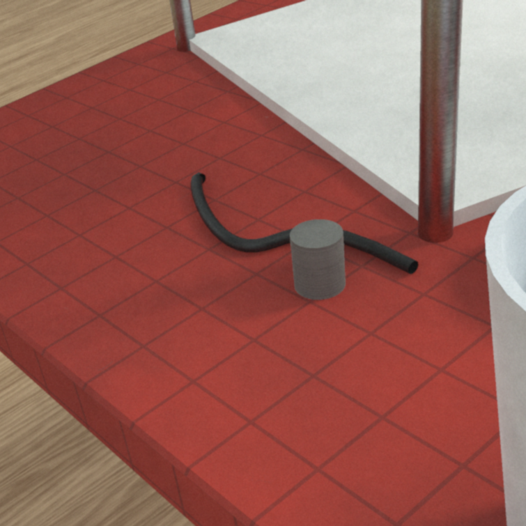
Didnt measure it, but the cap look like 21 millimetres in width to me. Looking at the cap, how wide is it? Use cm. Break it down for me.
Depth ≈ 31.0 cm
Endpoints: (292, 260), (344, 258)
Span in pixels = √((344 − 292)² + (260 − 258)²) = 52 px
Focal length ≈ 830 px
Actual span = depth × span in pixels / focal length = 31.0 × 52 / 830 = 1.9 cm
